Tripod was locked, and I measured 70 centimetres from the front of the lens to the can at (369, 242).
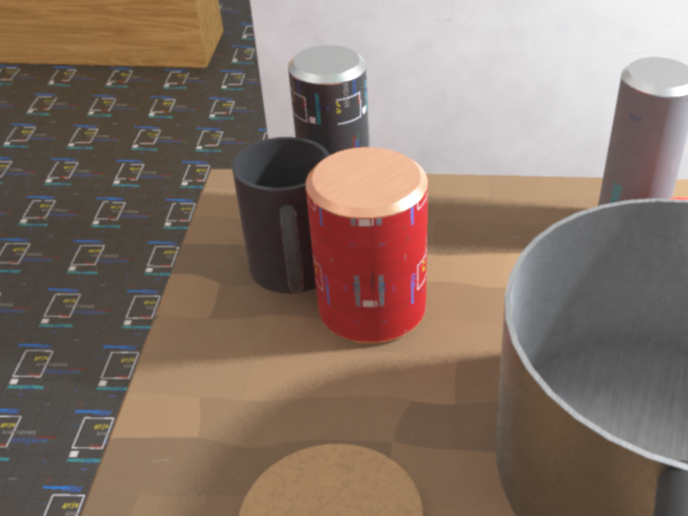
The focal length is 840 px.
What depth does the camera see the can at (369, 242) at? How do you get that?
Depth = 70.0 cm (your figure)
Answer: 70.0 cm
